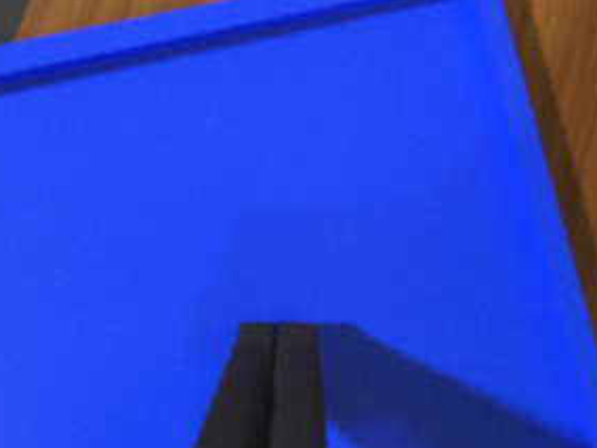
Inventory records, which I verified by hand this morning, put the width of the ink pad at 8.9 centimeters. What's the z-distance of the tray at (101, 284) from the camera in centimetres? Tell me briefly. Around 16.5 cm.
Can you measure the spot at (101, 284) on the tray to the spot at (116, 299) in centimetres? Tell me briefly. Close to 0.4 cm.
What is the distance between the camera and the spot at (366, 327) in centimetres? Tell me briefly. Somewhere near 17.2 cm.
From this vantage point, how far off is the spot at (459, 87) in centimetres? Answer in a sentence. Its depth is about 17.6 cm.
